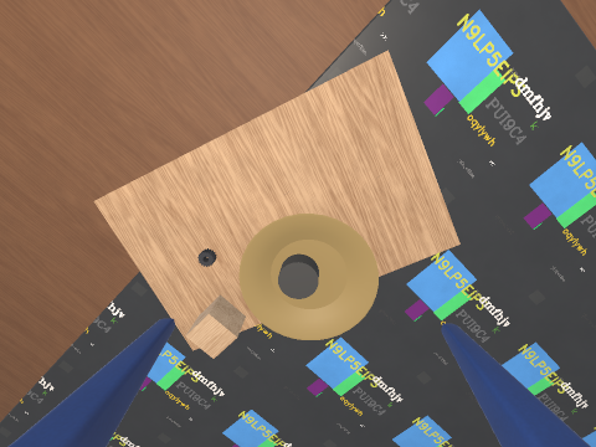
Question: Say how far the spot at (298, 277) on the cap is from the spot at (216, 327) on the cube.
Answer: Roughly 12.6 centimeters in a straight line.

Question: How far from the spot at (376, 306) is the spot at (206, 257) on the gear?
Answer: It's about 24.8 centimeters.

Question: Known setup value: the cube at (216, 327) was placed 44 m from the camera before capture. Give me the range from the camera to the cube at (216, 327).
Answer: 44 m can't be right. It looks like about 44 centimeters.

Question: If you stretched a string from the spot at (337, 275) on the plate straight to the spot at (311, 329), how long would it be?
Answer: It's about 8.8 centimeters.

